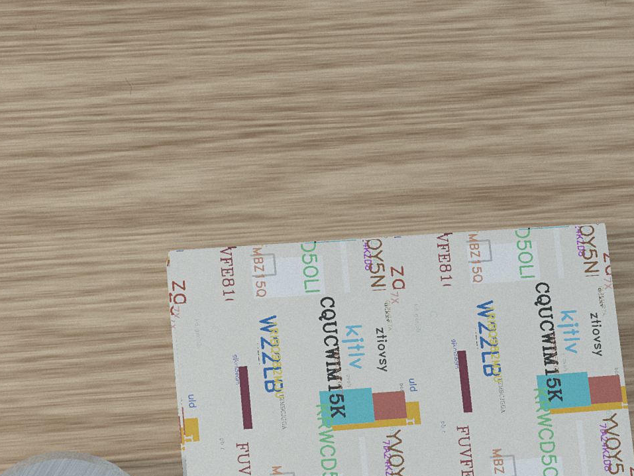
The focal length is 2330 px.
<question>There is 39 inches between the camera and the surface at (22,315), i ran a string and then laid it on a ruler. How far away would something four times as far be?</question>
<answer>156 inches</answer>
